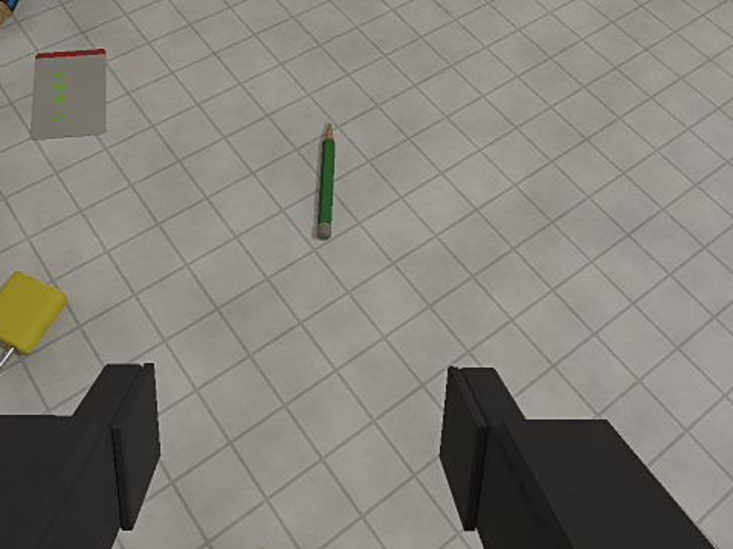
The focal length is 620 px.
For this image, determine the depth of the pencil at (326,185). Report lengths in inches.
17.1

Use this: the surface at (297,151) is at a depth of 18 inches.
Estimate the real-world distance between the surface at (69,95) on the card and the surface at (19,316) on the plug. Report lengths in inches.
7.4

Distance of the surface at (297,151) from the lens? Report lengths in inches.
18

